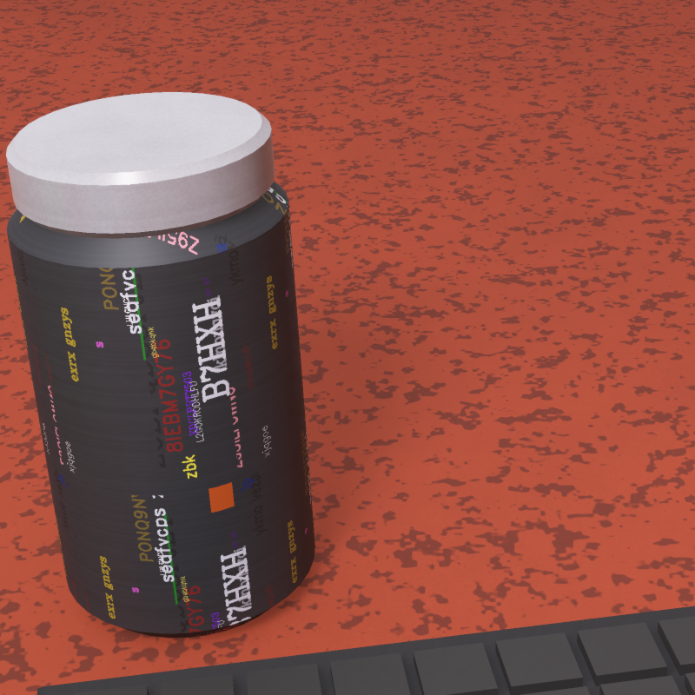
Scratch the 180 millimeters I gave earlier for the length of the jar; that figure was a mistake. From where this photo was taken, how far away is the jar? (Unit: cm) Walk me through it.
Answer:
Real size: about 13.3 cm
Endpoints: (127, 95), (217, 632)
Apparent size = sqrt((217 - 127)^2 + (632 - 95)^2) = 544 px
Focal length: about 1480 px
Depth = focal length * real size / apparent size = 1480 * 13.3 / 544 = 36.2 cm
